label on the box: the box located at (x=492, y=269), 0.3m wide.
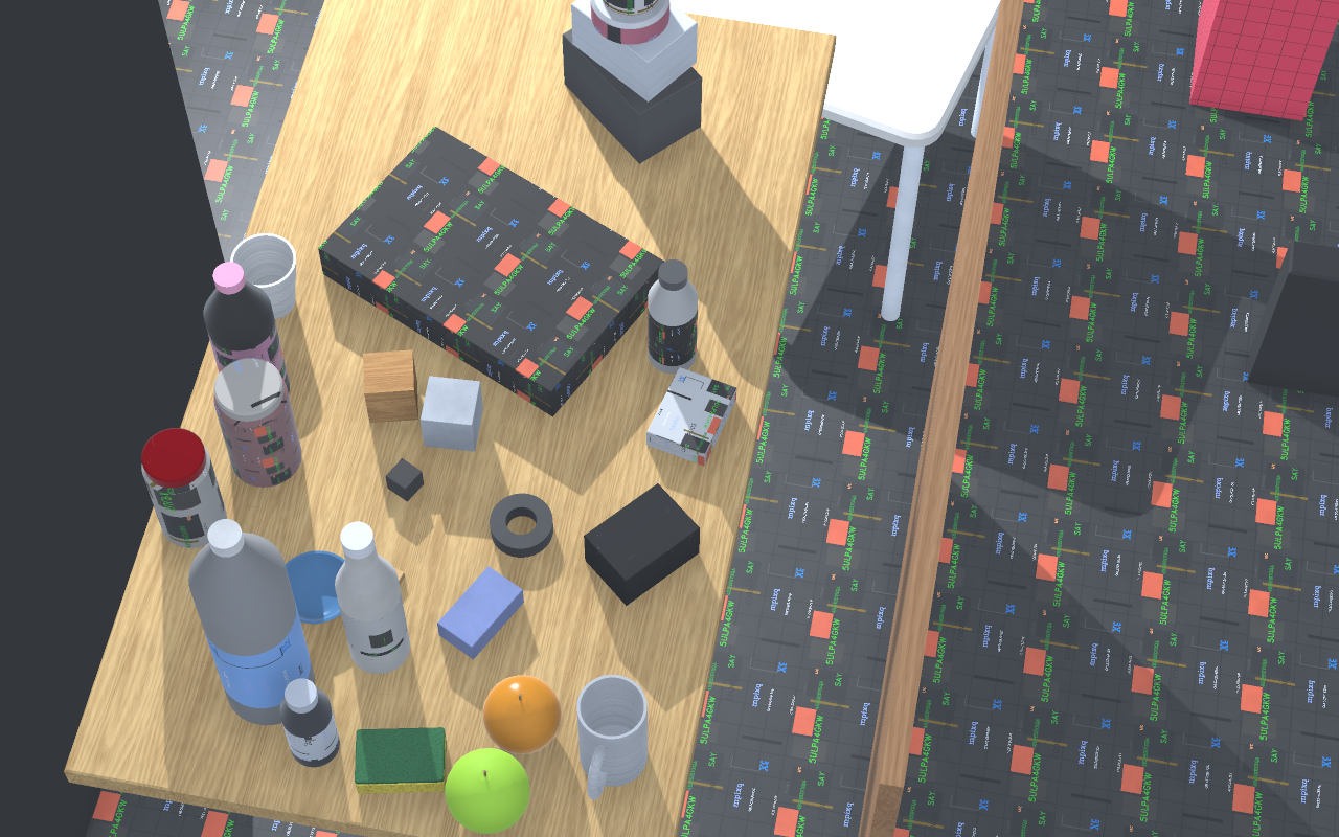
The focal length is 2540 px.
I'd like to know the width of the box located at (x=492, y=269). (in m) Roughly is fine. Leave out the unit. 0.3
